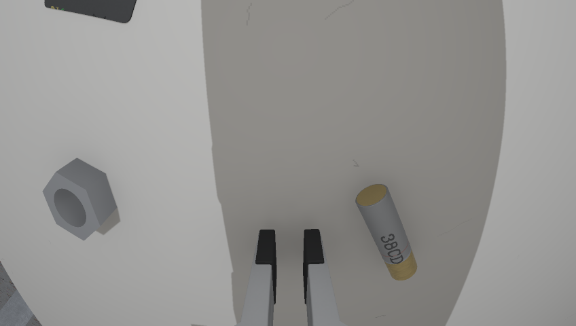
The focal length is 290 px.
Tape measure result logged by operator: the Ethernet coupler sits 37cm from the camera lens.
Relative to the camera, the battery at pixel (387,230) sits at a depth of 11cm.
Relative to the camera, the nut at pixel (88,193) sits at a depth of 10cm.
